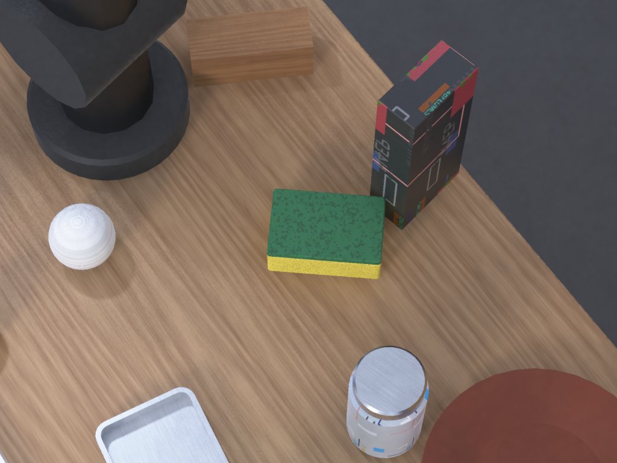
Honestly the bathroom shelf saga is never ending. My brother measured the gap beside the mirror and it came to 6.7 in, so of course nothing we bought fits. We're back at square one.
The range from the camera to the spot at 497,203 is 83.7 in.
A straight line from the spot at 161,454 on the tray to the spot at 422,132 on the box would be 13.2 in long.
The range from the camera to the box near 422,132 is 46.7 in.
